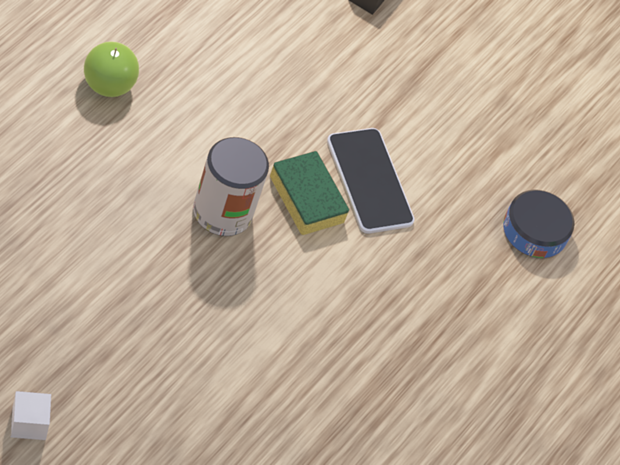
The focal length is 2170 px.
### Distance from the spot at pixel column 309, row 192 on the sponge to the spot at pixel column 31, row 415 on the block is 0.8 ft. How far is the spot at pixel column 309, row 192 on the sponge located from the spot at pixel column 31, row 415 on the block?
0.8 ft.

